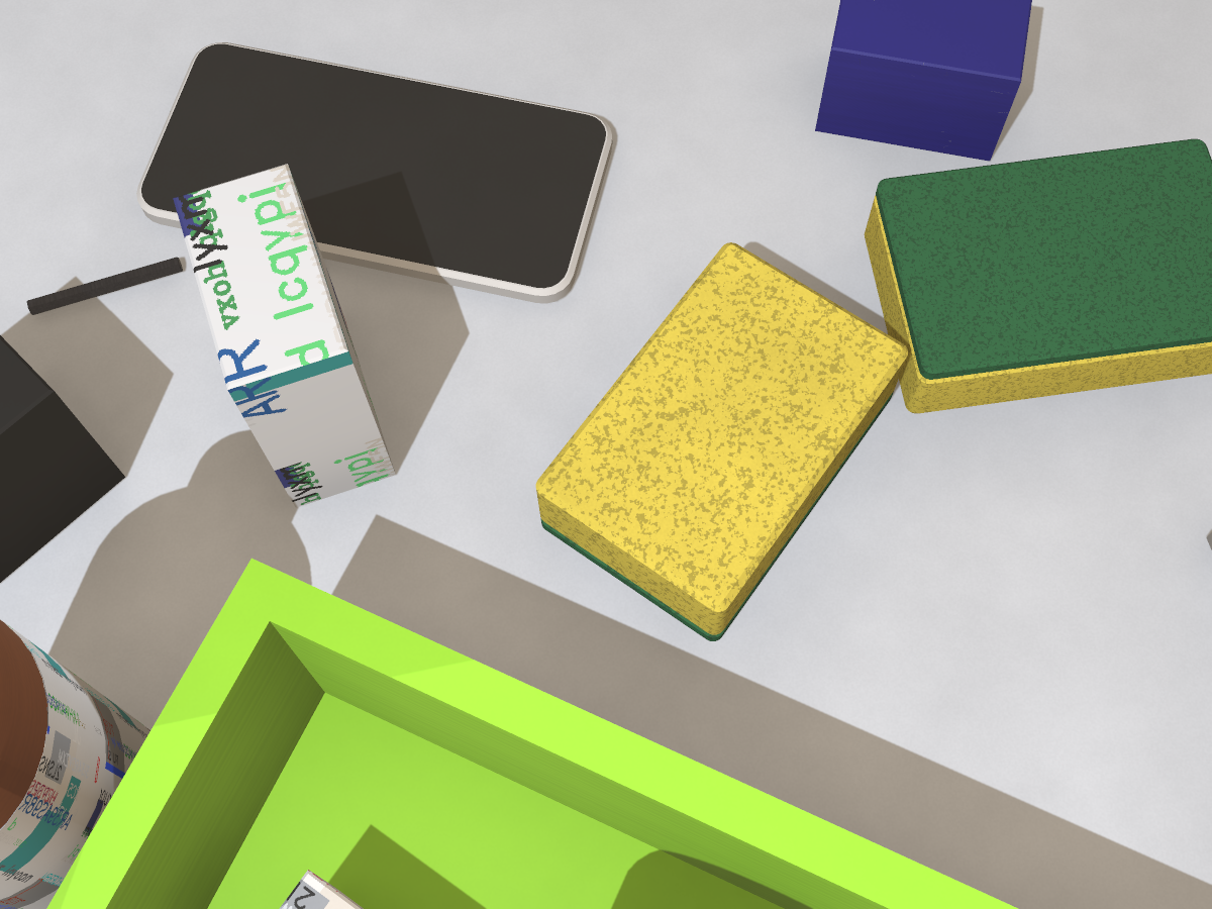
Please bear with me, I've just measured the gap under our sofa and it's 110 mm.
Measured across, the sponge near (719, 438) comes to 67 mm.
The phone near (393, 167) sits 492 mm from the camera.
